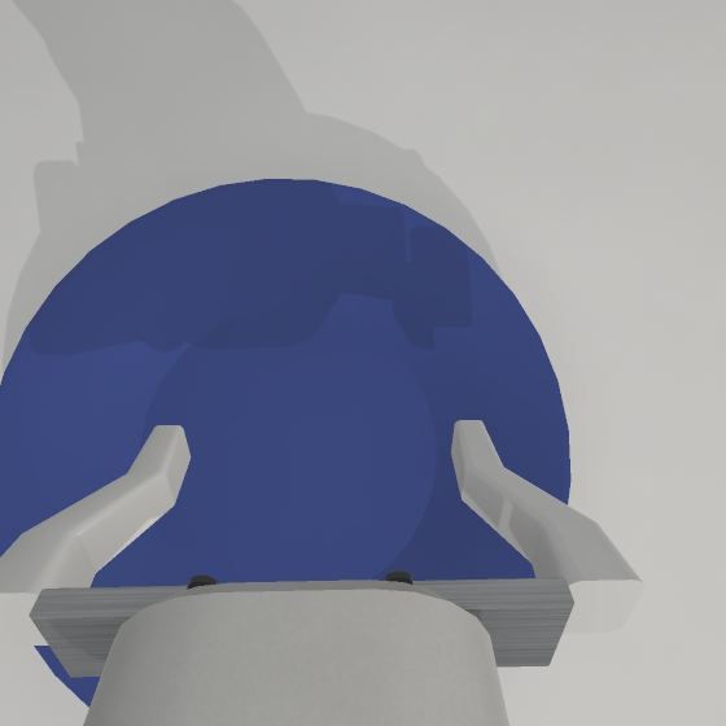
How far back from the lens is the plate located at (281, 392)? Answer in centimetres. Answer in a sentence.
The camera is 17.9 cm from the plate located at (281, 392).
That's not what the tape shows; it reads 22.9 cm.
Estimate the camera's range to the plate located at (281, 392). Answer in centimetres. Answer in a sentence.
It's 22.9 cm away.
